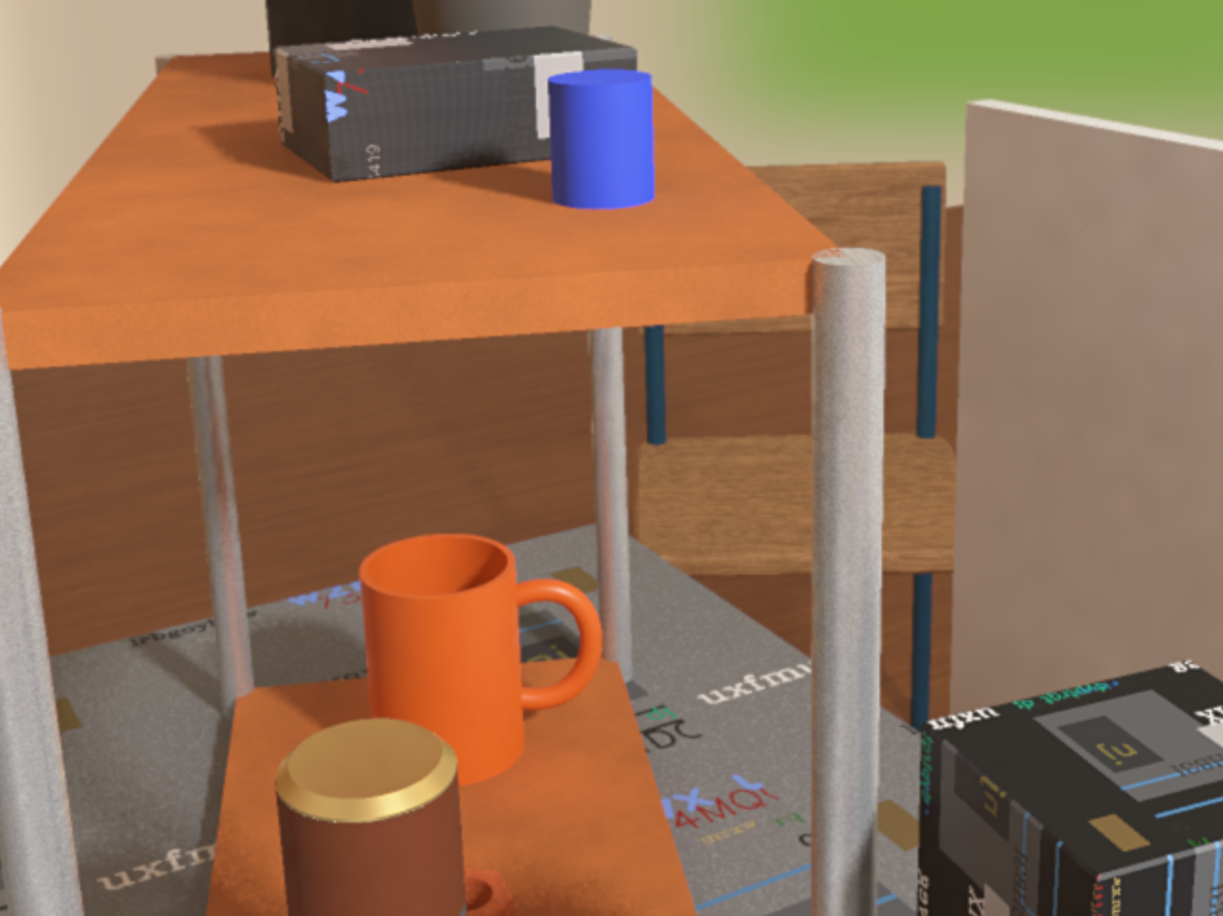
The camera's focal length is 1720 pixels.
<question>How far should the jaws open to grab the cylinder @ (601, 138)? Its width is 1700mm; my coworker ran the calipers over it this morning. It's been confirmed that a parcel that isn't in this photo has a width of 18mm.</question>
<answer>About 25mm, going by the photo. Is 1700mm a typo?</answer>
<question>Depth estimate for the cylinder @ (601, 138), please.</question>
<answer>Estimated at 417mm.</answer>
